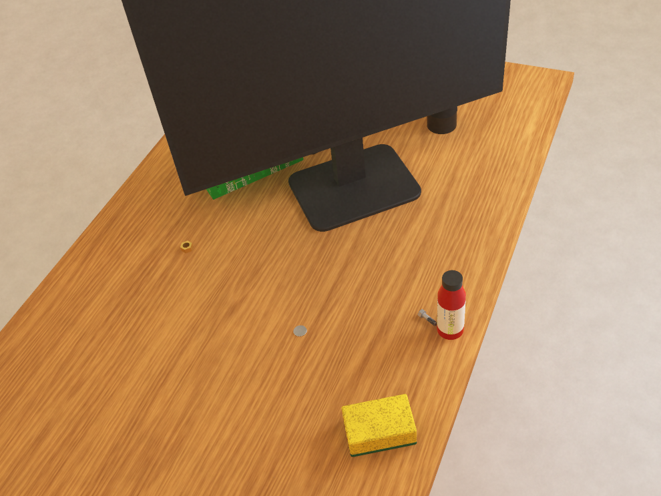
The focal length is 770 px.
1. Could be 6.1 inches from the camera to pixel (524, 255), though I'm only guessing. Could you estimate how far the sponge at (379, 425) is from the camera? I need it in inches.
42.3 inches
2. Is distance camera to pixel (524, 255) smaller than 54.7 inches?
nope
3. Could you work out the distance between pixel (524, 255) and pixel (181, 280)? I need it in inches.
46.2 inches
